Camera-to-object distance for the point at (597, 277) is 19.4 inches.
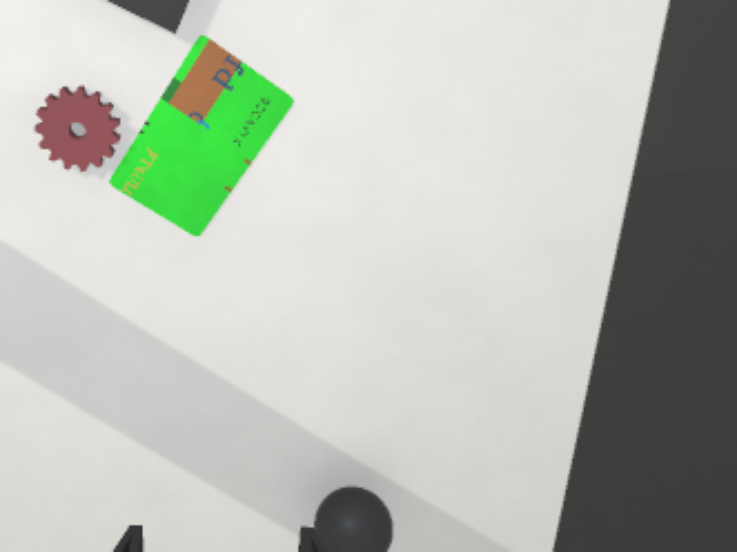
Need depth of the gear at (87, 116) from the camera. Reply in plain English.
In camera coordinates, the gear at (87, 116) has a depth of 14.4 inches.
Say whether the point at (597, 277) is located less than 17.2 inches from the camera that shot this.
no
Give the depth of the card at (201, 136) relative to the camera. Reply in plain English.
The card at (201, 136) is at a depth of 15.5 inches.
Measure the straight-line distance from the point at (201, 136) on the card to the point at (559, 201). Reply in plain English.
Measured point to point, the point at (201, 136) on the card and the point at (559, 201) are 8.9 inches apart.
